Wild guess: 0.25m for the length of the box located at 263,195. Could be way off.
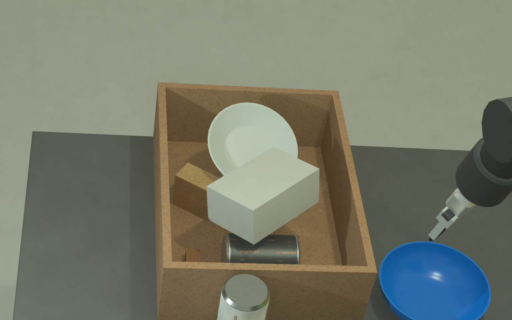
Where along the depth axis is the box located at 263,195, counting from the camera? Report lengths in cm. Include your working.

Physical size ≈ 16.4 cm
Edge pixels: (217, 224), (308, 163)
Size in the image = √((308 - 217)² + (224 - 163)²) = 110 px
Focal length ≈ 1110 px
Distance from the camera = focal length × physical size / size in the image = 1110 × 16.4 / 110 = 165.5 cm
